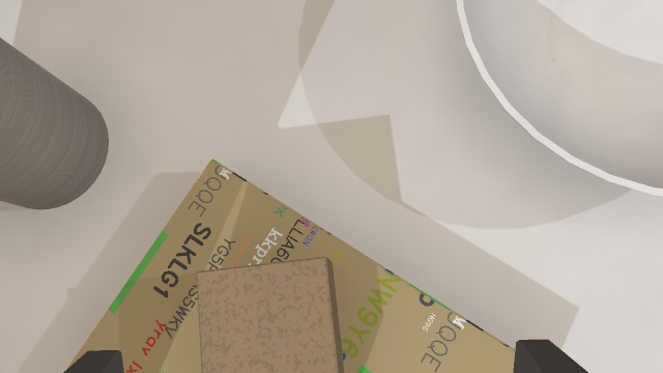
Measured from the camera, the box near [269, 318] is 217 mm away.
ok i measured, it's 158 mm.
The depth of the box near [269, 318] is 158 mm.
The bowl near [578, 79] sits 209 mm from the camera.
